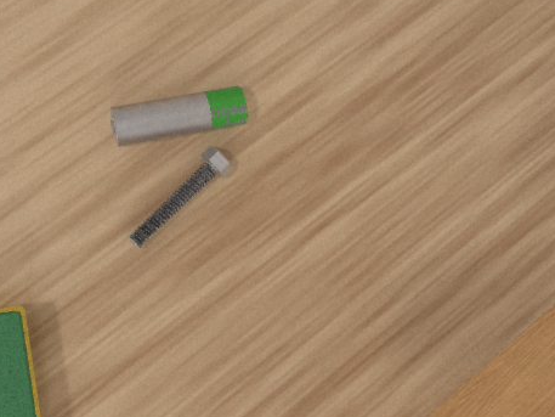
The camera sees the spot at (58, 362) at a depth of 415 mm.
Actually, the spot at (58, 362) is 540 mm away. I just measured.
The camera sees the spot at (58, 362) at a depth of 540 mm.
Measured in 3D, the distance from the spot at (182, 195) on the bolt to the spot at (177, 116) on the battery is 54 mm.
